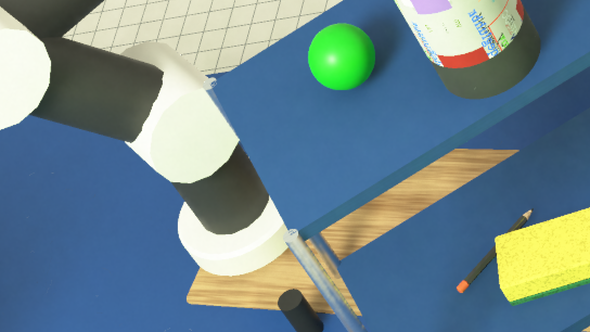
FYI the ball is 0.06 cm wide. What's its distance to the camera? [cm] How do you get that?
0.06 cm can't be right, so I'll go by the picture.
Real size ≈ 5.5 cm
Edge pixels: (308, 56), (374, 56)
Apparent size = 374 - 308 = 66 px
Focal length ≈ 2440 px
Depth = focal length × real size / apparent size = 2440 × 5.5 / 66 = 203.3 cm
